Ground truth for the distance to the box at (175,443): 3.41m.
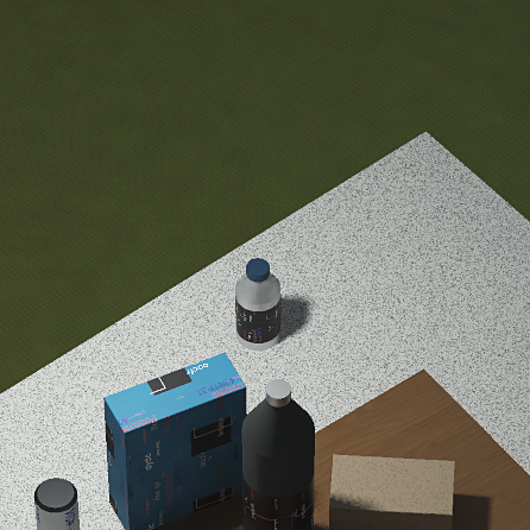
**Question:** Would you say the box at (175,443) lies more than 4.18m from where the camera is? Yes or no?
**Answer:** No.

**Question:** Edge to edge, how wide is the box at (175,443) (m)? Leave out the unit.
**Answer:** 0.13

